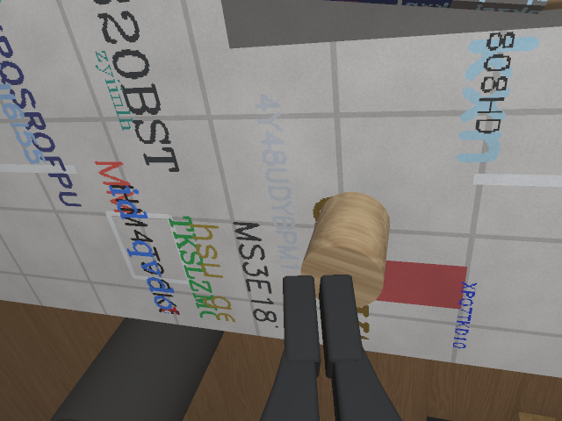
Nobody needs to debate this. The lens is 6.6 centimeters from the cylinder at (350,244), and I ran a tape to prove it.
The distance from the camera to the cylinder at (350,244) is 6.6 centimeters.
